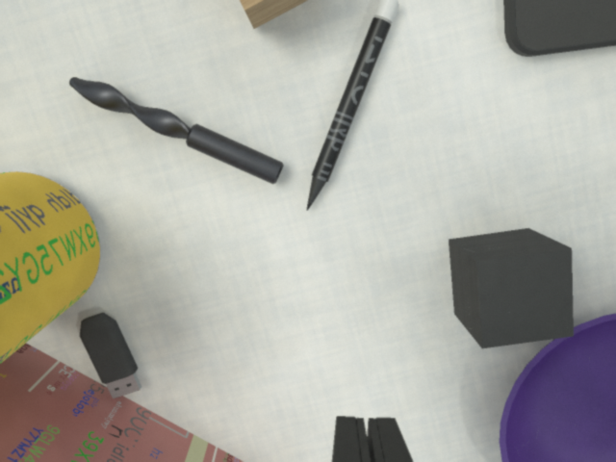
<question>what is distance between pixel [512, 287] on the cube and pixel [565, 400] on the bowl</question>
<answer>9.1cm</answer>
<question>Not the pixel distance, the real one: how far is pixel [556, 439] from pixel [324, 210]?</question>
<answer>16.5cm</answer>
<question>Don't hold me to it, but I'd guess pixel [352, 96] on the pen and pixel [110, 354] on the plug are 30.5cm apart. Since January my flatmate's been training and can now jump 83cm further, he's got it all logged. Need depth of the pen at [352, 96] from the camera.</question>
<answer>20.3cm</answer>
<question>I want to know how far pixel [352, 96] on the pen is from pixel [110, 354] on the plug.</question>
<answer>15.9cm</answer>
